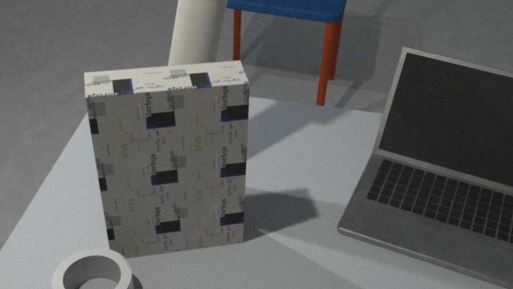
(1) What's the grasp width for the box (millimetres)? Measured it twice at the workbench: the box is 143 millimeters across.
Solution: 143 millimeters
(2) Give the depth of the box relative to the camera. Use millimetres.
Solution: 603 millimeters
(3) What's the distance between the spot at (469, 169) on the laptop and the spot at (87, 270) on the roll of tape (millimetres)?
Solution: 472 millimeters
